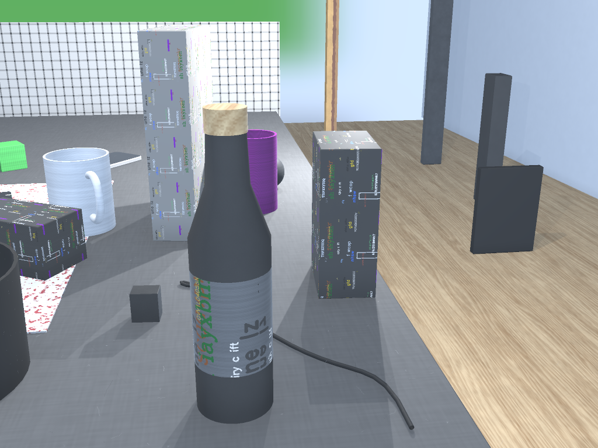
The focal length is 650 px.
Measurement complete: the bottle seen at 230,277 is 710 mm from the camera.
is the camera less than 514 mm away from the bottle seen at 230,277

no

